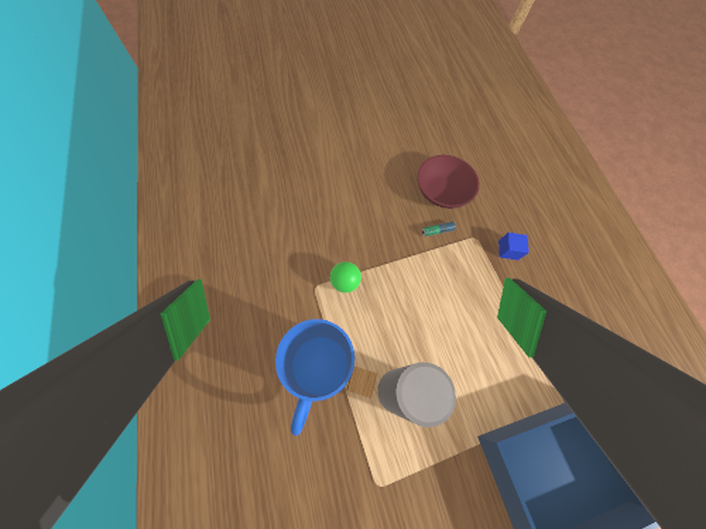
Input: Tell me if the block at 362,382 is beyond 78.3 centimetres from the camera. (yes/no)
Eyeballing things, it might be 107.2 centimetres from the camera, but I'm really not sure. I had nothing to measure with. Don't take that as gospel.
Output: No
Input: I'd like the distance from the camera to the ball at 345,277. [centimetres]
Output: About 39.8 centimetres
